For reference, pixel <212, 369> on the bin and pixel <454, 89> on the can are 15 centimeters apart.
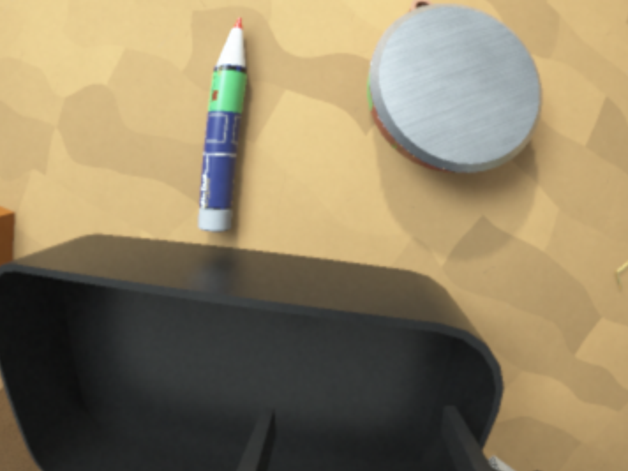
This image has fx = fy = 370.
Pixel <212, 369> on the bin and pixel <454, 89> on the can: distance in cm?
It comes to 15 centimeters.
